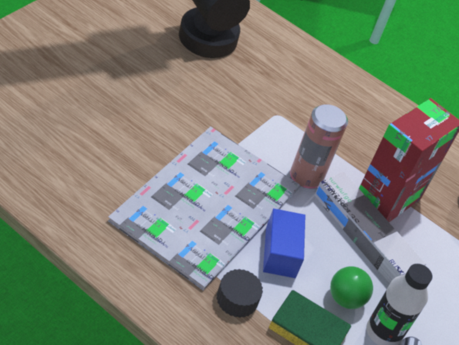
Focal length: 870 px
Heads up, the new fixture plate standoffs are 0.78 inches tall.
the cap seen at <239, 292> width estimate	2.2 inches
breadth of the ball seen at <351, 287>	2.2 inches
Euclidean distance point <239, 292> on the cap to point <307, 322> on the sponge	3.8 inches
